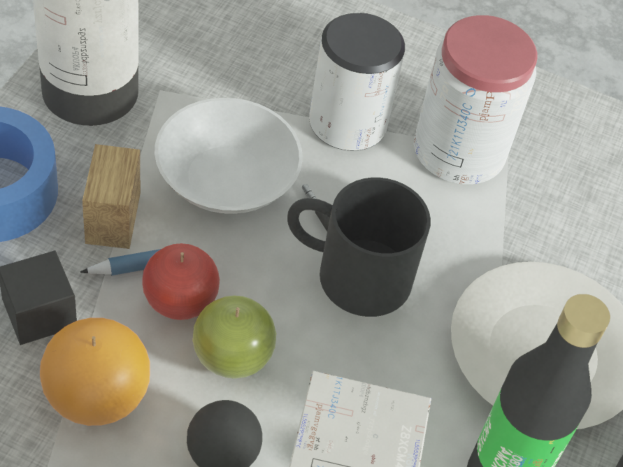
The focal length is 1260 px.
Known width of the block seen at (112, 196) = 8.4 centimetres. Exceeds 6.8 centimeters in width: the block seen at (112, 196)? Yes
